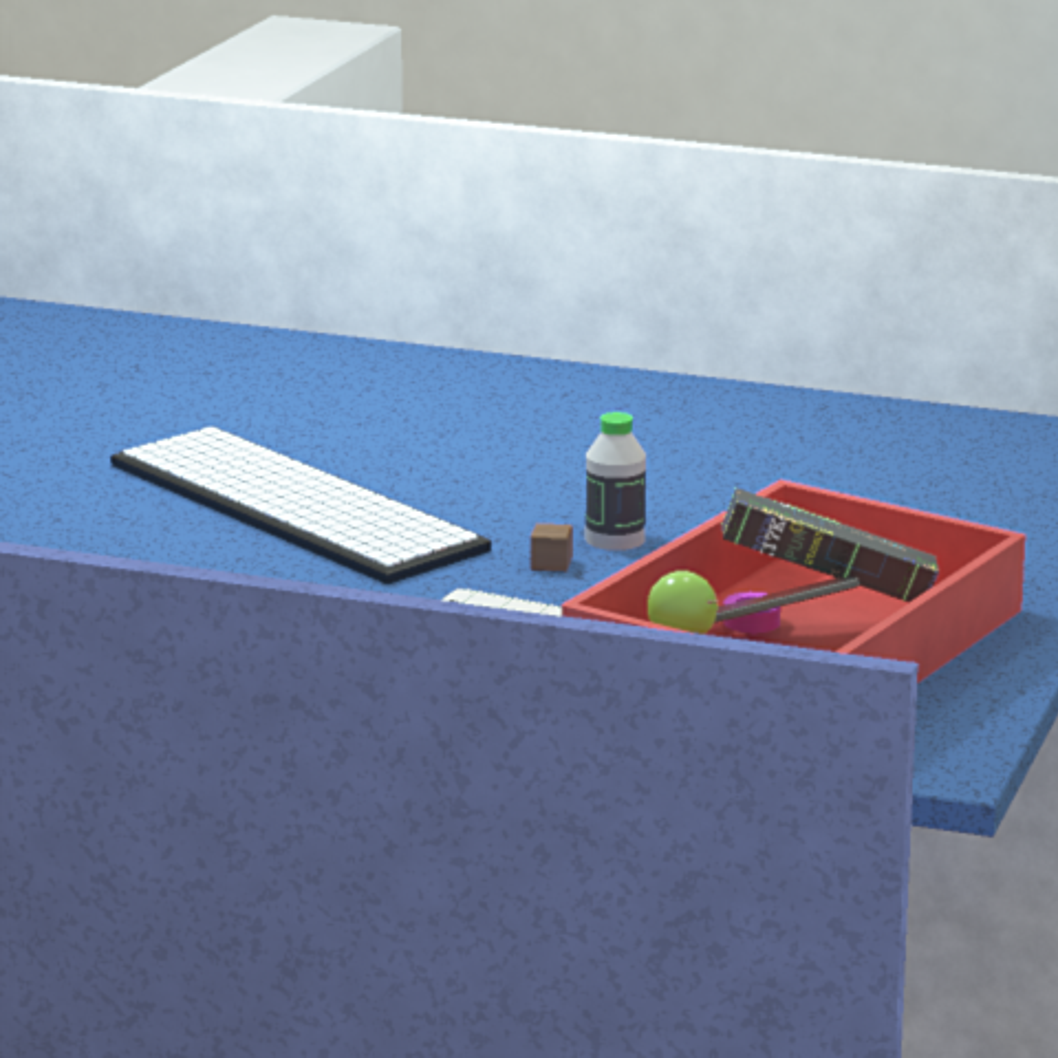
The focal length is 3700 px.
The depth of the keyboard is 3.59 m.
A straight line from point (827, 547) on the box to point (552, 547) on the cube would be 0.3 m long.
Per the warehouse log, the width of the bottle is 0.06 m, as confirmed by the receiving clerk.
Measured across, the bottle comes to 0.06 m.
